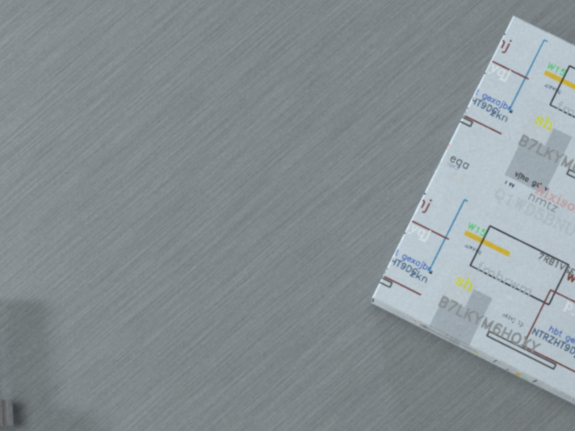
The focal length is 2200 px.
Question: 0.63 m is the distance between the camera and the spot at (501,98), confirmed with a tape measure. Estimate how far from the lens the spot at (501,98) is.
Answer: 0.63 m

